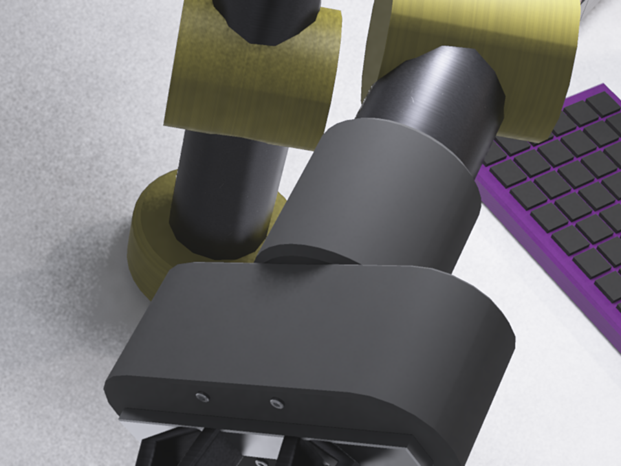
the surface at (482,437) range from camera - 86 centimeters.
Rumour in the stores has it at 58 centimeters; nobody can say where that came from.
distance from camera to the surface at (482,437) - 86 centimeters.
